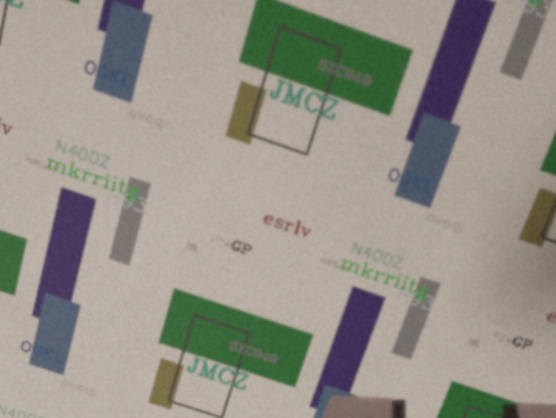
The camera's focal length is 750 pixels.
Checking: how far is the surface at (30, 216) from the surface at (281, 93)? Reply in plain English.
Somewhere around 5.7 cm.
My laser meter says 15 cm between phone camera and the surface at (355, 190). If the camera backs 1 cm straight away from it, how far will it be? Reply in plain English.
It works out to 16 cm.
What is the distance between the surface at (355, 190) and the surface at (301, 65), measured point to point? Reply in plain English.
It comes to 2.6 cm.
